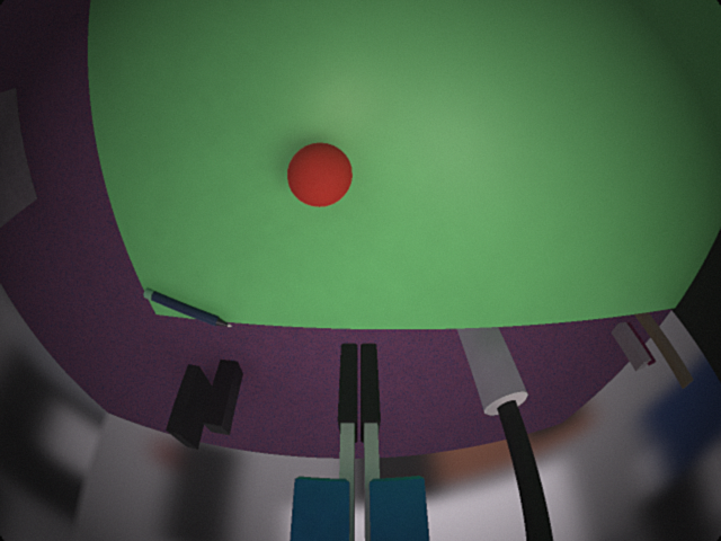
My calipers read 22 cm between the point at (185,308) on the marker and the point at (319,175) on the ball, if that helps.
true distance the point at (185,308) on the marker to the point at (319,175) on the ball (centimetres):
22
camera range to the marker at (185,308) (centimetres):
26
